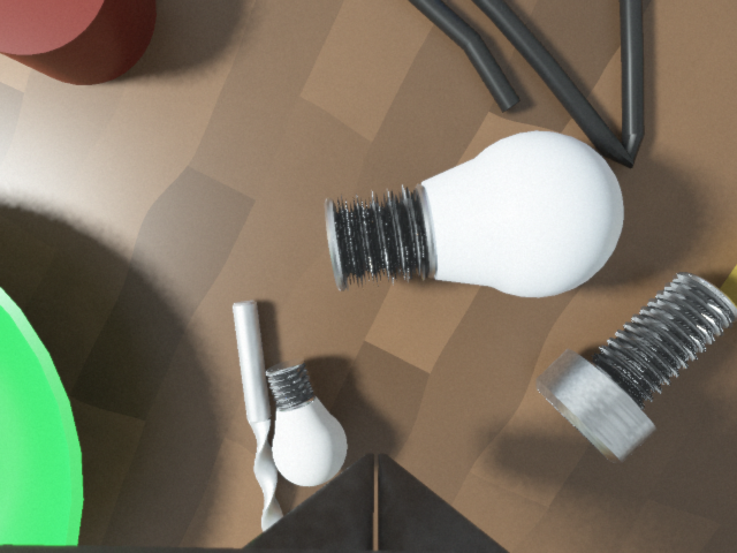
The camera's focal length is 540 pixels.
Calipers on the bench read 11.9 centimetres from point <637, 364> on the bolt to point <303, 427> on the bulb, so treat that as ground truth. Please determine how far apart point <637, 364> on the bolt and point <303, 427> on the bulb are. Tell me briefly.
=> 11.9 centimetres, as you mentioned.
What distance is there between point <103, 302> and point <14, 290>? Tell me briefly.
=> It comes to 3.5 centimetres.
